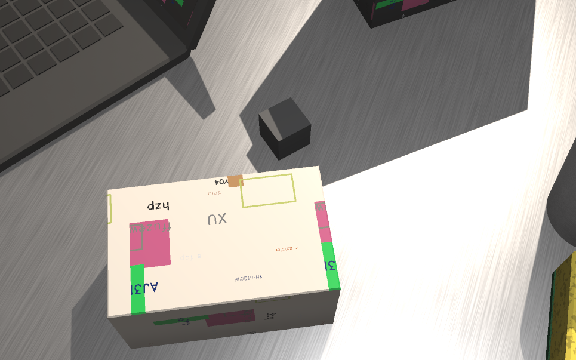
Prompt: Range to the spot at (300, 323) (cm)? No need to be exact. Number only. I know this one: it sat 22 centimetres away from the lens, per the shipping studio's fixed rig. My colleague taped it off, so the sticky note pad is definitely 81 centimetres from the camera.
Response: 22

